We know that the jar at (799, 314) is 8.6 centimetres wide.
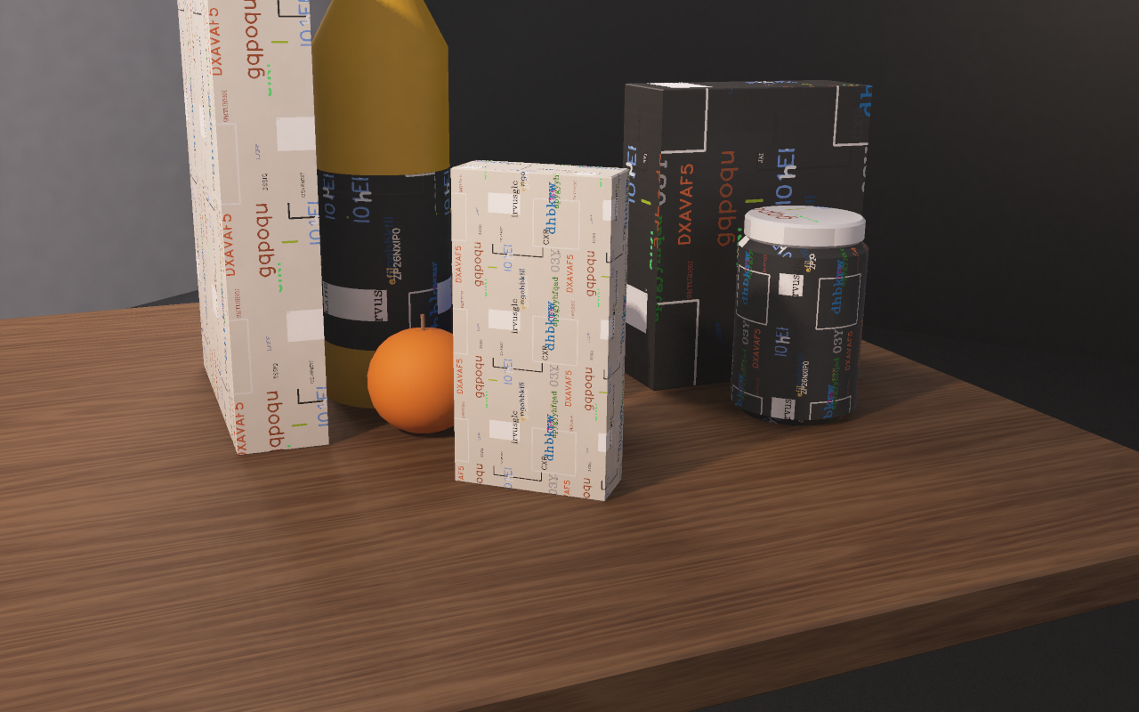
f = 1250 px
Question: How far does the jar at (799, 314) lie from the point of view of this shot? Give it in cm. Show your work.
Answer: Physical size: about 8.6 cm (your figure)
Edges: (735, 312), (862, 318)
Size in pixels = sqrt((862 - 735)^2 + (318 - 312)^2) = 127 px
Depth = focal length * physical size / size in pixels = 1250 * 8.6 / 127 = 84.6 cm
